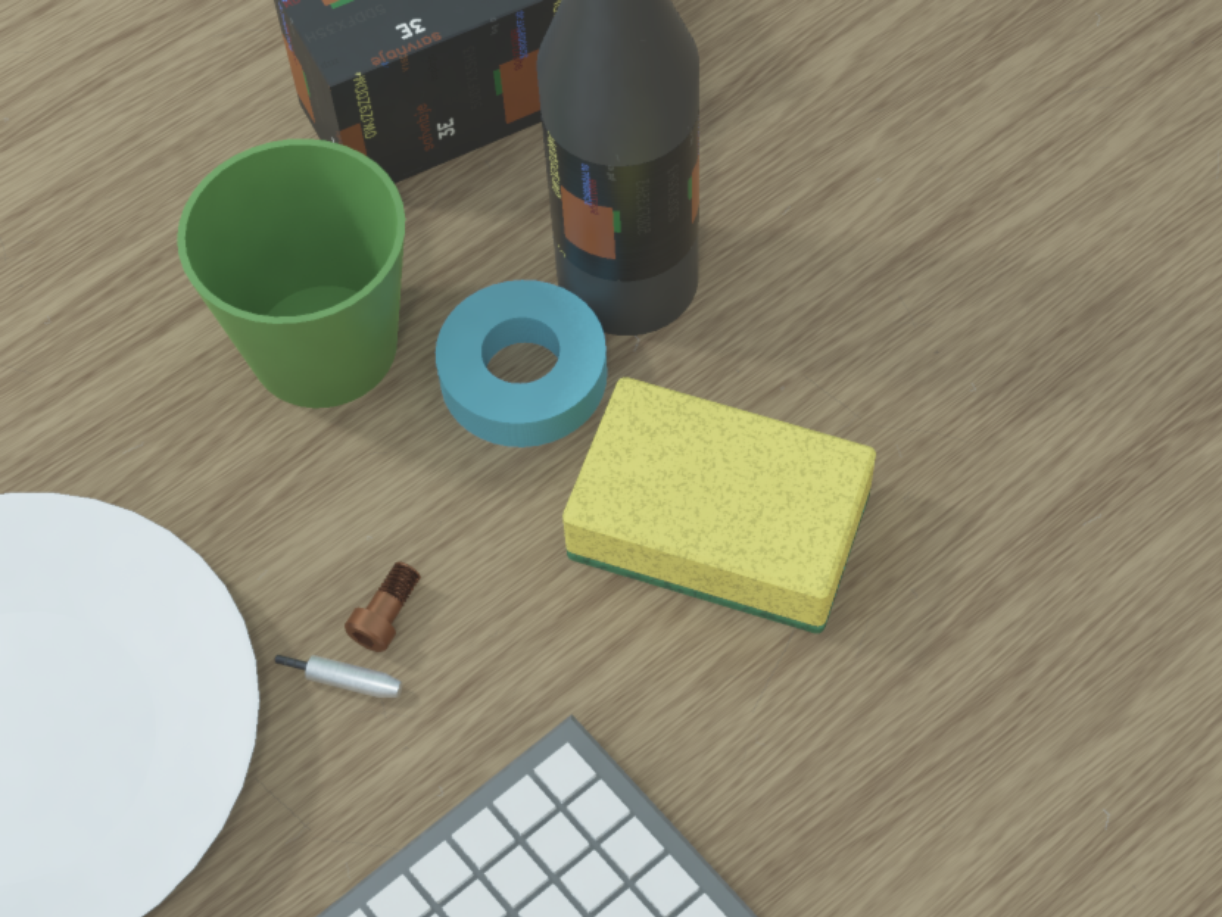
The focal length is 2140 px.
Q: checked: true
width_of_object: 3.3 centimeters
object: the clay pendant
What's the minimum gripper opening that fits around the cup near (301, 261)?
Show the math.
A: Depth ≈ 81.9 cm
Edge pixels: (222, 328), (401, 203)
Size in pixels = sqrt((401 - 222)^2 + (328 - 203)^2) = 218 px
Actual size = depth * size in pixels / focal length = 81.9 * 218 / 2140 = 8.3 cm
